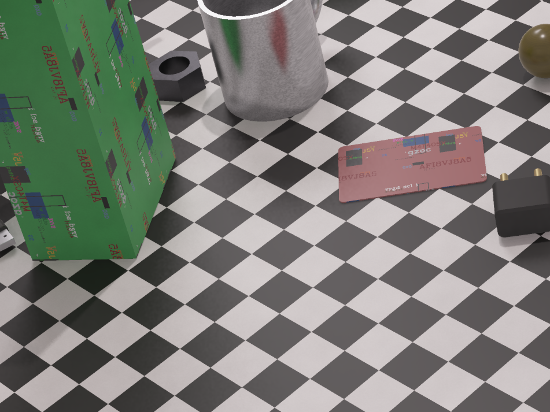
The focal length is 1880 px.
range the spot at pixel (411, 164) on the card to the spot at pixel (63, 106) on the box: 21.2 cm.
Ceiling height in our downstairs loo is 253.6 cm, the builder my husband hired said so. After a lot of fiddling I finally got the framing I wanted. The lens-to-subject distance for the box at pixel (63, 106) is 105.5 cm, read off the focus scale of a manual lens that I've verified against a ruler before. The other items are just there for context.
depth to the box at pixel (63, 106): 105.5 cm.
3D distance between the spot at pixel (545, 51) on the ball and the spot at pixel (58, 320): 34.1 cm.
